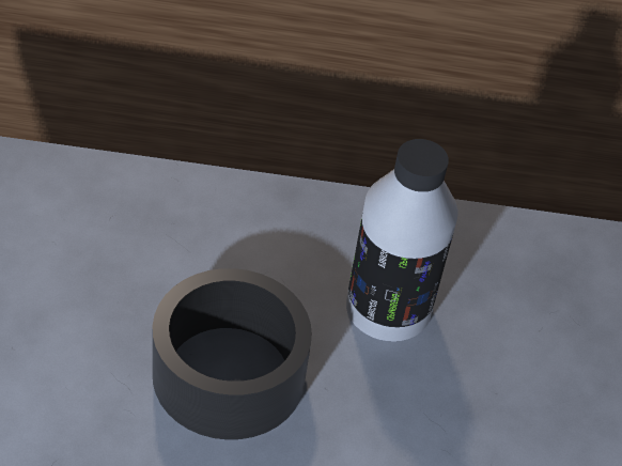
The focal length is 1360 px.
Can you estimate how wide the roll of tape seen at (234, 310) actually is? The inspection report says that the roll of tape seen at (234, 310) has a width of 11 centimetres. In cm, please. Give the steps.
True size = 11.0 cm (given)
Answer: 11.0 cm
